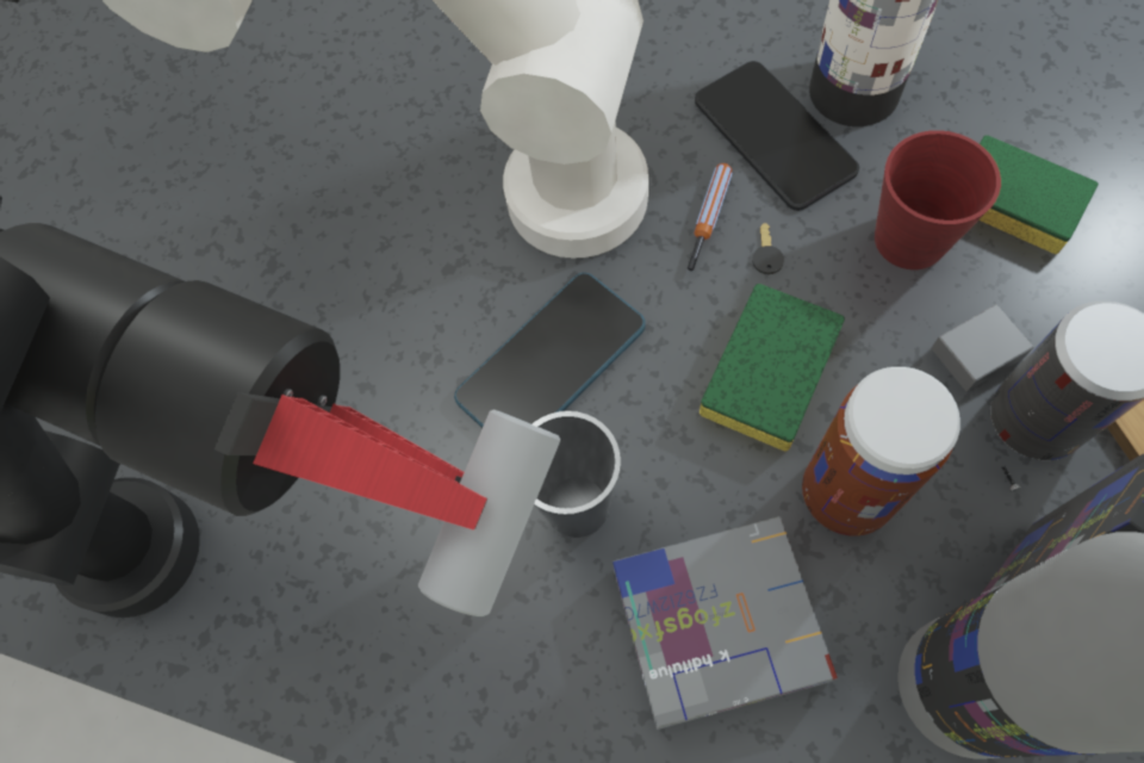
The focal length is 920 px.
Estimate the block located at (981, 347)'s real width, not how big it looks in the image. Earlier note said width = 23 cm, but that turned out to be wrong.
approx. 5.7 cm
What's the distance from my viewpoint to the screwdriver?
approx. 73.6 cm
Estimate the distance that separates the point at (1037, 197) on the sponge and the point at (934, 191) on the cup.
approx. 7.7 cm
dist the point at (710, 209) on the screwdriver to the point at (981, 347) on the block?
approx. 22.7 cm
